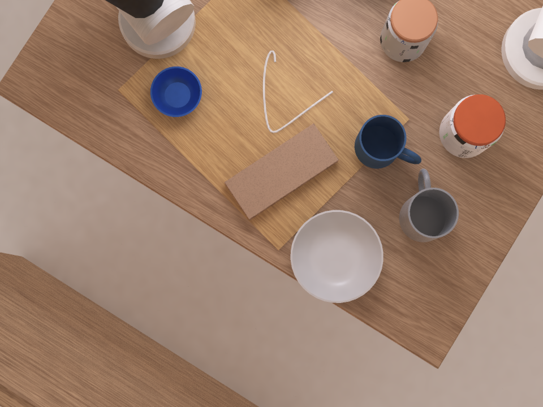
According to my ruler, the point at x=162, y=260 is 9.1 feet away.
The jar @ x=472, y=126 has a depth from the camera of 5.6 feet.
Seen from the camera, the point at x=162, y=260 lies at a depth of 9.1 feet.
